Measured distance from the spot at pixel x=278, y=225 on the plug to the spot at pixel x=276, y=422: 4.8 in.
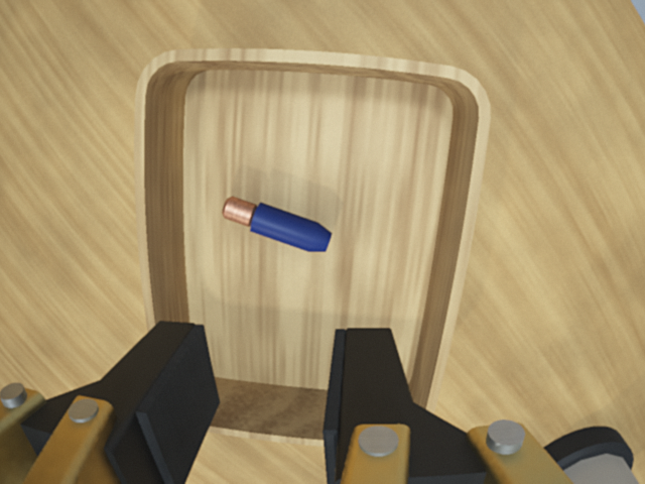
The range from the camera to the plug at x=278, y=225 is 8.8 in.
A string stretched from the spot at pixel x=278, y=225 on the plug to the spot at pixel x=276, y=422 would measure 4.8 in.
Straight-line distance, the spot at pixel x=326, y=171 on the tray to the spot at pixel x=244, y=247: 2.6 in.
